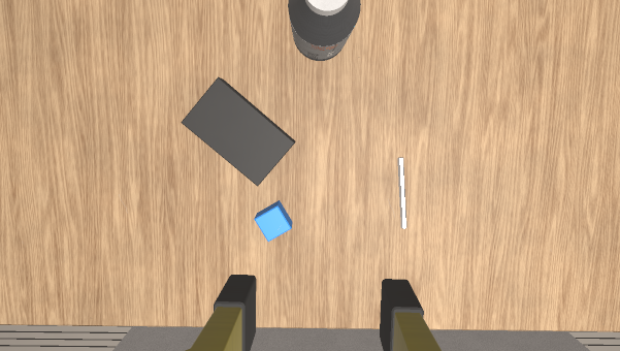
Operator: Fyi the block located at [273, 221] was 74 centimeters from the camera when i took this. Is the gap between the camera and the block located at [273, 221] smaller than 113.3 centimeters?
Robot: yes
